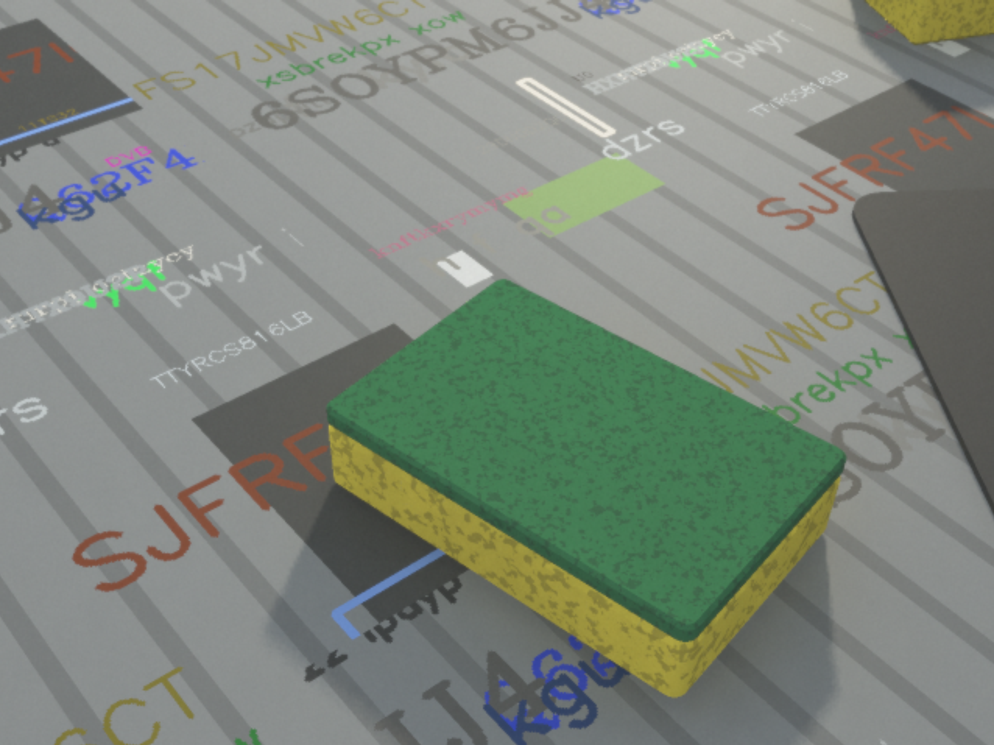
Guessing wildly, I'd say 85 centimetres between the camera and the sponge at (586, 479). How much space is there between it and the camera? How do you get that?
Physical size ≈ 11.3 cm
Edge pixels: (405, 347), (775, 586)
Apparent size = √((775 - 405)² + (586 - 347)²) = 440 px
Focal length ≈ 1260 px
Depth = focal length × physical size / apparent size = 1260 × 11.3 / 440 = 32.4 cm
